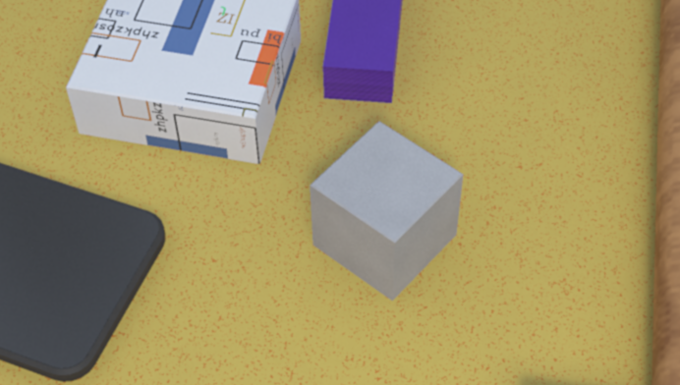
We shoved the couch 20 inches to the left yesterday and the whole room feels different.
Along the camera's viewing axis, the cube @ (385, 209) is 17 inches out.
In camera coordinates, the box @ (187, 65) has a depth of 20 inches.
